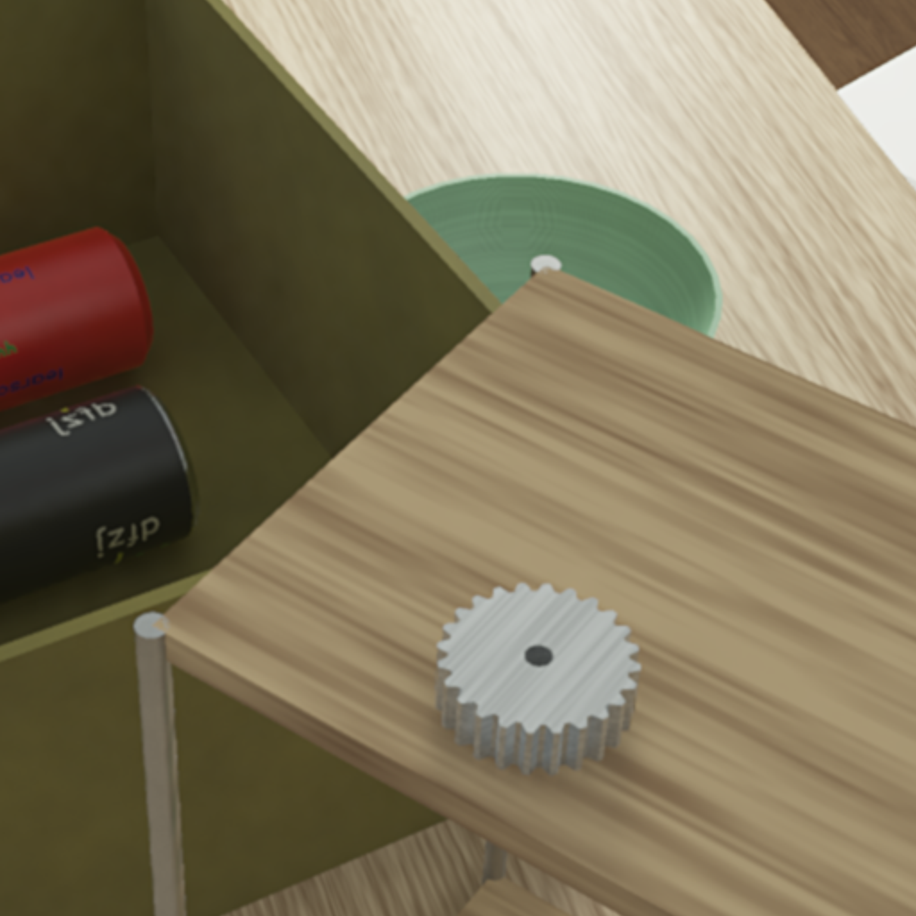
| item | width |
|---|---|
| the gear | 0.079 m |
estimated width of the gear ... 0.079 m.
